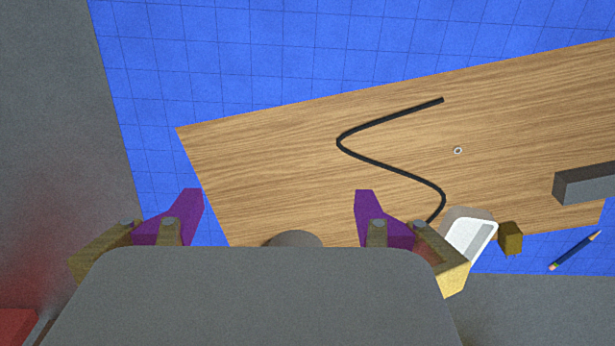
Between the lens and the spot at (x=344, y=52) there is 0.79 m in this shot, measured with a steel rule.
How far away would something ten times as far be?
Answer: 7.9 m
